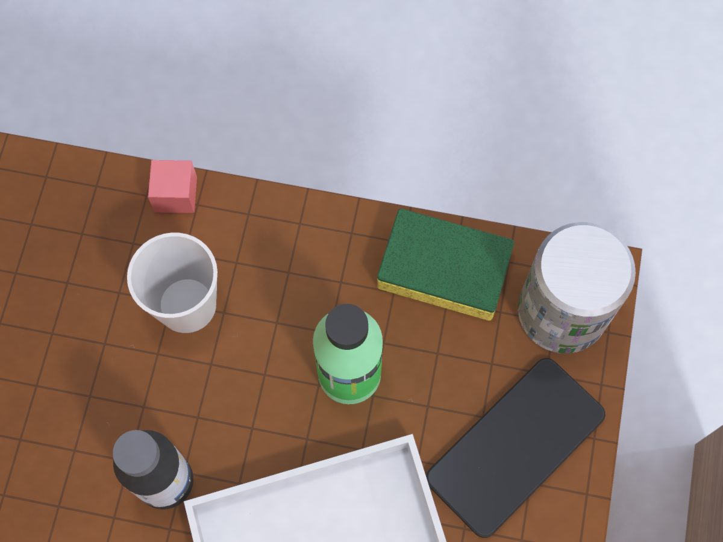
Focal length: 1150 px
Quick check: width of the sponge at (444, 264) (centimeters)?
roughly 6.9 cm
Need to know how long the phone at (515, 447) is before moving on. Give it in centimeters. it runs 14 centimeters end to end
14 cm
